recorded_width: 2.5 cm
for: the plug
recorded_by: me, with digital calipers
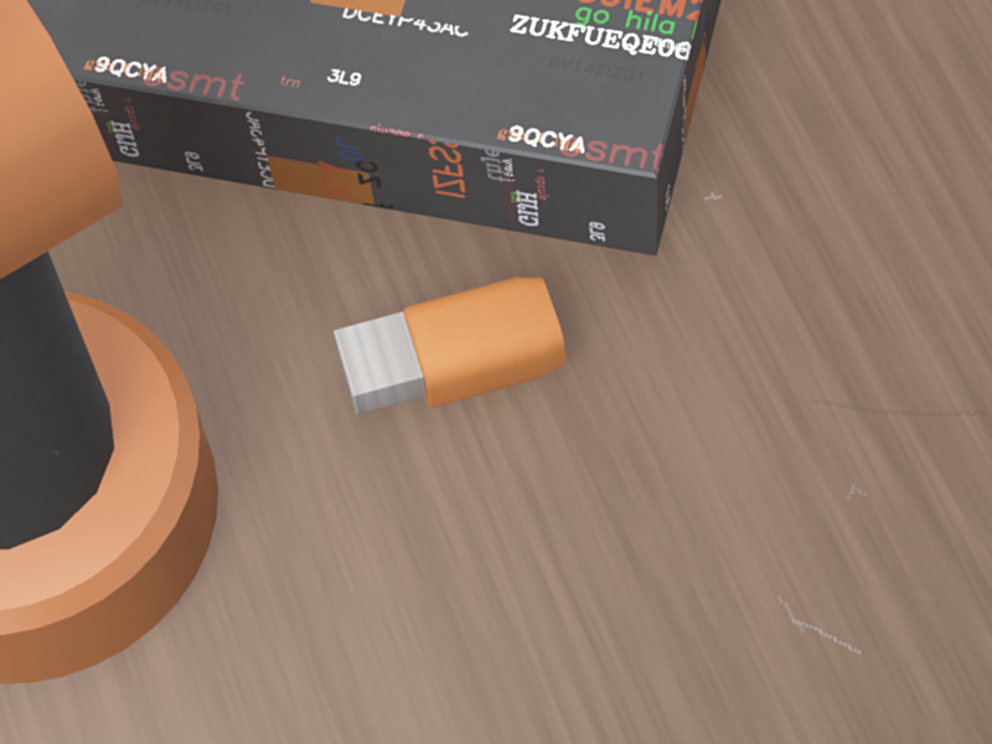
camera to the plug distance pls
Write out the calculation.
Actual size ≈ 2.5 cm (your figure)
Opposite edges: (438, 299), (465, 399)
Size in pixels = √((465 - 438)² + (399 - 299)²) = 104 px
Focal length ≈ 2400 px
Distance = focal length × actual size / size in pixels = 2400 × 2.5 / 104 = 57.7 cm
